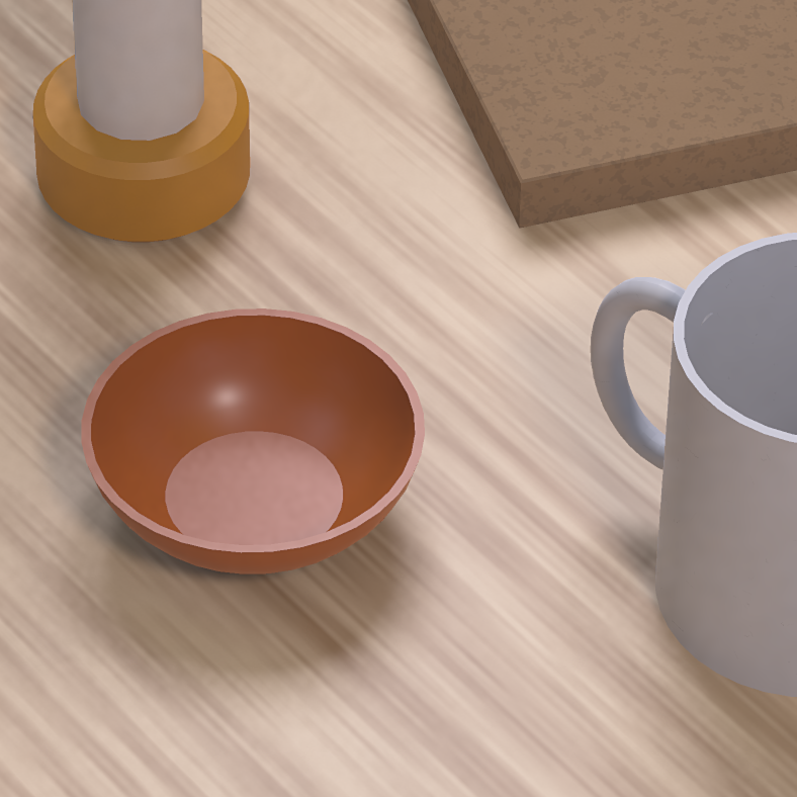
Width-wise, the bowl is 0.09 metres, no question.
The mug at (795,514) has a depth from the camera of 1.12 metres.
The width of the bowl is 0.09 metres.
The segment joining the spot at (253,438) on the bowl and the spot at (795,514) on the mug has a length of 0.17 metres.
